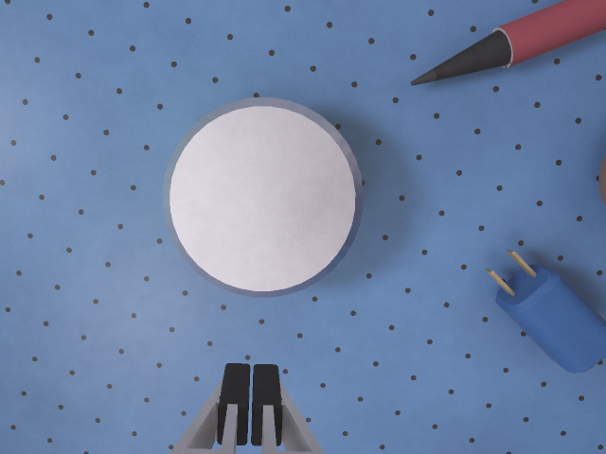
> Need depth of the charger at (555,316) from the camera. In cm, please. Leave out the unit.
21.7
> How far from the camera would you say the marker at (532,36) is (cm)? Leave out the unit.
20.9
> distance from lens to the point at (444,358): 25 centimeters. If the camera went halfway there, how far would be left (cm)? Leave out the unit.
12.5
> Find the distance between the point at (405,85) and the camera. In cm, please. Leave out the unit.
22.9
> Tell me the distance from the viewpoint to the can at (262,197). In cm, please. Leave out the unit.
19.8
